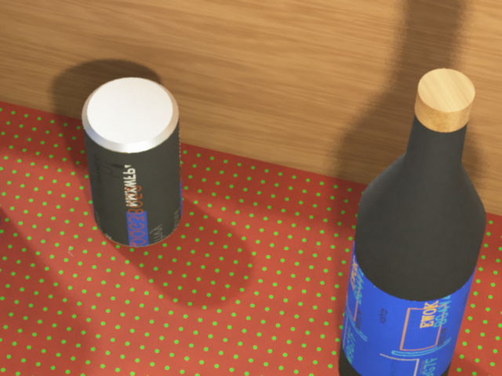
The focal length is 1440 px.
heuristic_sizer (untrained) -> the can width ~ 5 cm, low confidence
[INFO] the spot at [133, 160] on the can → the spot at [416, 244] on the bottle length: 23 cm
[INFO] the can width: 6 cm
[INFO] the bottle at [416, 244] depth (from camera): 82 cm
